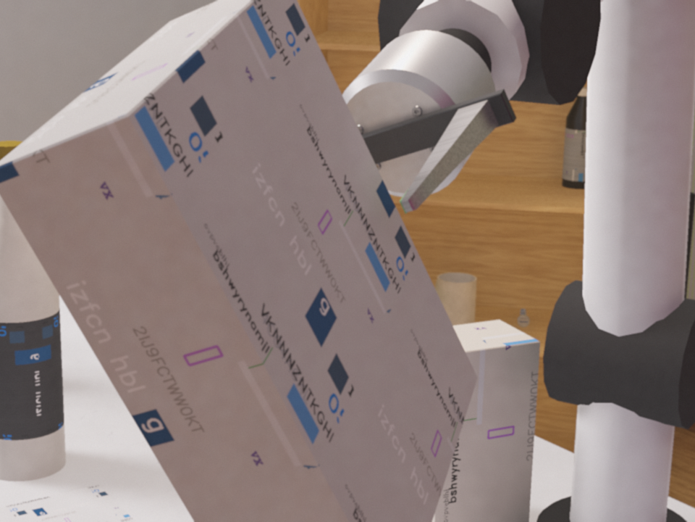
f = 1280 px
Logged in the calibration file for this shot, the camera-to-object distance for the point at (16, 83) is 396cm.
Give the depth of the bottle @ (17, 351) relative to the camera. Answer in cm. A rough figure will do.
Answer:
106cm.
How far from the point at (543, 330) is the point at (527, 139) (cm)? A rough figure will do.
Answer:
35cm.
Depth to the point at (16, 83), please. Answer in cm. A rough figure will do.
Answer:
396cm.
